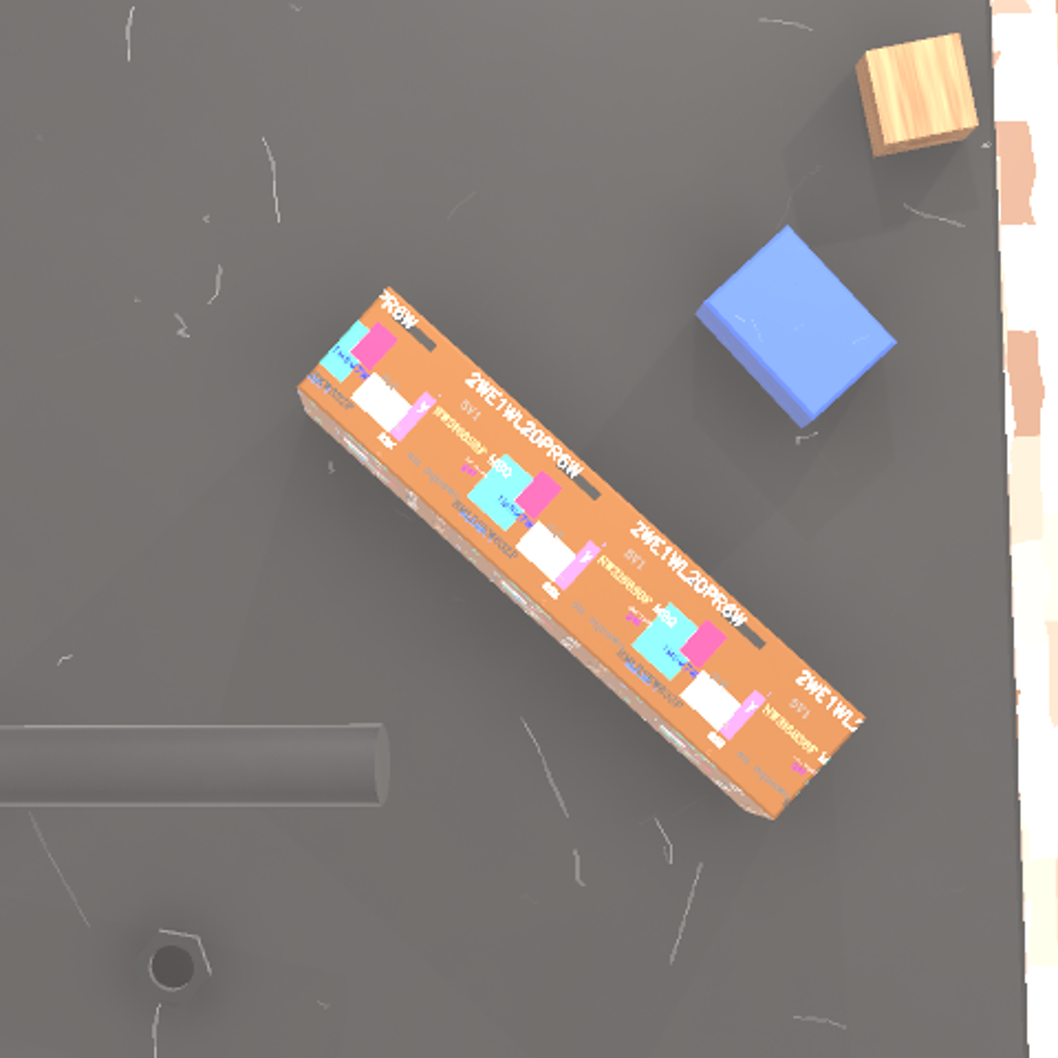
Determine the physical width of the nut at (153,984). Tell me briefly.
It's about 19 millimeters across.
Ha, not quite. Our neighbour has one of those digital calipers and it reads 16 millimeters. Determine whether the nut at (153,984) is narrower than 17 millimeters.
Yes.
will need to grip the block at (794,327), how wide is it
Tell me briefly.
37 millimeters
